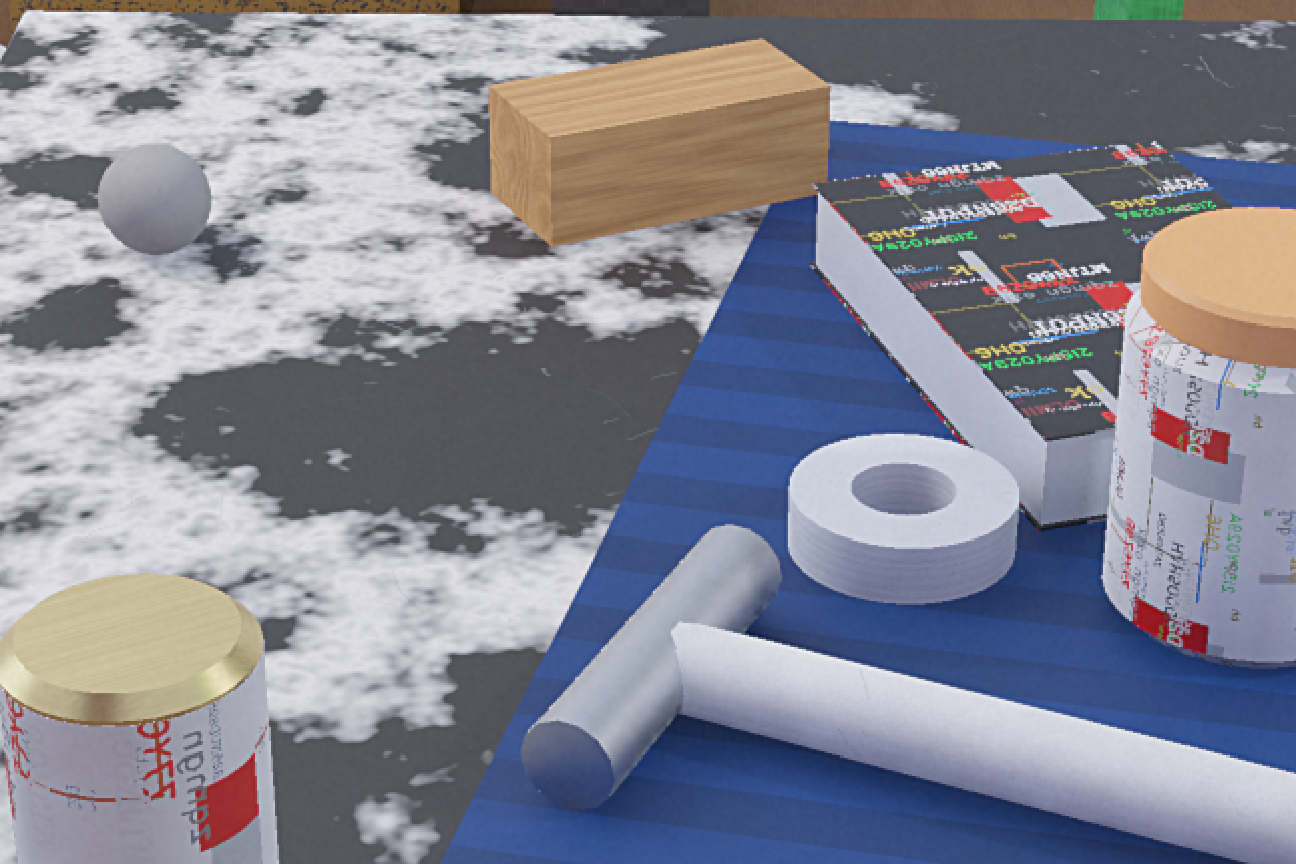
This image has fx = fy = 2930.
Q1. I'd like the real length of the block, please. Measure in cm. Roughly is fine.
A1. 13 centimetres

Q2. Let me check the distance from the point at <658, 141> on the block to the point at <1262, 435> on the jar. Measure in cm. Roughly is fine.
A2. 35 centimetres

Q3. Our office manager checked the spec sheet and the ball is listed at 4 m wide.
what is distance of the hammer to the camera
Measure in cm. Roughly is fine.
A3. 75 centimetres

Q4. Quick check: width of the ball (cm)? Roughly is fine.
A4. Roughly 4 centimetres. The 4 m figure must have the wrong number or unit.

